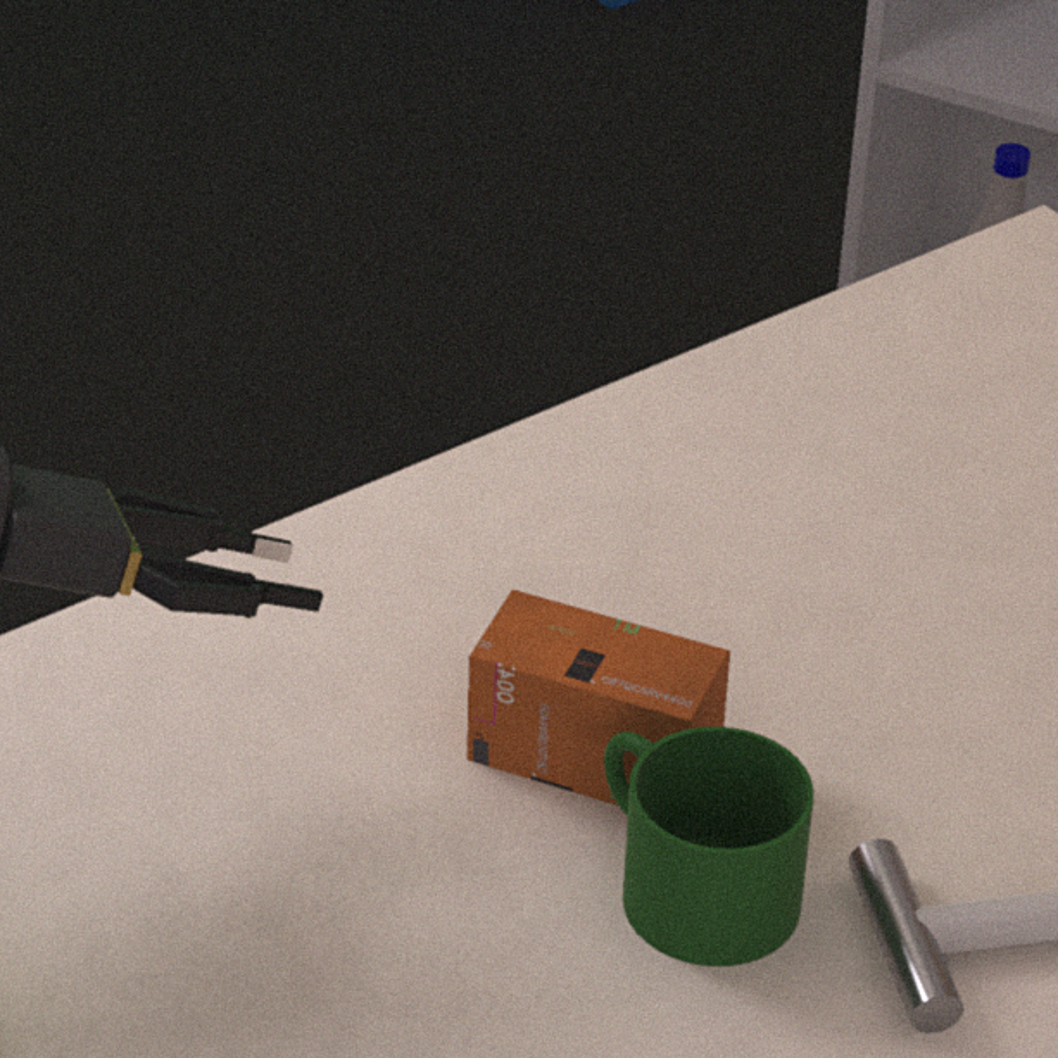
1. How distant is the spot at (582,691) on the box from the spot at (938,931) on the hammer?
0.22 metres
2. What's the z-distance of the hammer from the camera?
1.66 metres
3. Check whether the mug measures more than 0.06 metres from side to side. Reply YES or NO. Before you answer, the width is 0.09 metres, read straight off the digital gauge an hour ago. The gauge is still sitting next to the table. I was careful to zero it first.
YES
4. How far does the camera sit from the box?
1.71 metres
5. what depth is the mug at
1.71 metres
